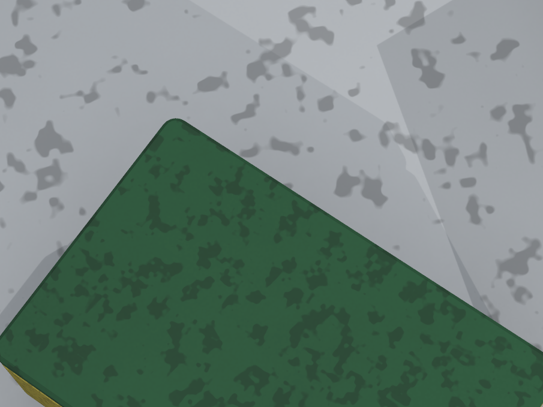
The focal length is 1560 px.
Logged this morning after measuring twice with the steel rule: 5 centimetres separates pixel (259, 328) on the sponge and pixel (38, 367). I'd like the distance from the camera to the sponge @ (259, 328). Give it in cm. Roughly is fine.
35 centimetres
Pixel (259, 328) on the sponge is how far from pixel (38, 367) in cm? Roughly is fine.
5 centimetres
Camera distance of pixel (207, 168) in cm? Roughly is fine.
36 centimetres
